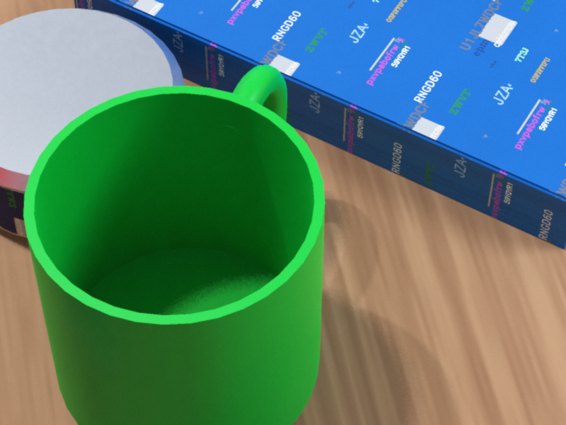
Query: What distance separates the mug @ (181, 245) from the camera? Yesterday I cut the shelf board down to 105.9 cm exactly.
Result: 55.1 cm from the camera.
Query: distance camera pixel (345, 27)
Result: 58.5 cm, roughly.
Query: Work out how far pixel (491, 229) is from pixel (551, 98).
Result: 5 cm
